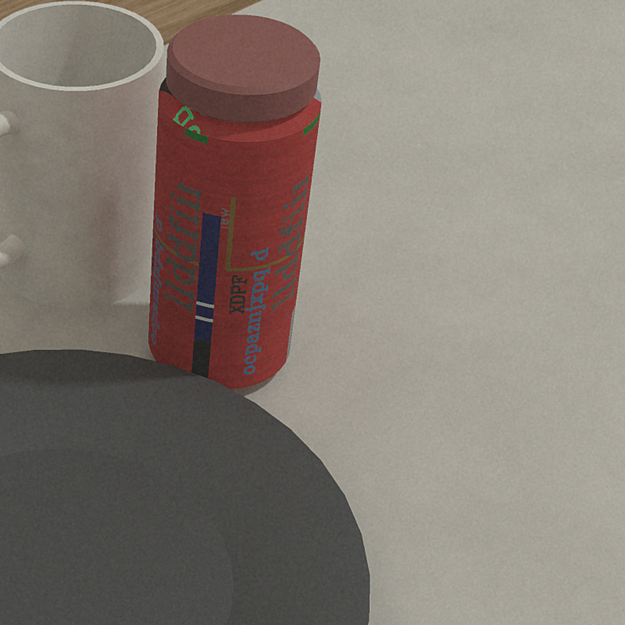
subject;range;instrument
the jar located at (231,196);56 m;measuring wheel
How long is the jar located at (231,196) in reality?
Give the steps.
56 m can't be right, so I'll go by the picture.
Depth: about 56.0 cm
Edges: (205, 377), (250, 15)
Size in the image = sqrt((250 - 205)^2 + (377 - 15)^2) = 365 px
Focal length: about 1430 px
Real size = depth * size in the image / focal length = 56.0 * 365 / 1430 = 14.3 cm
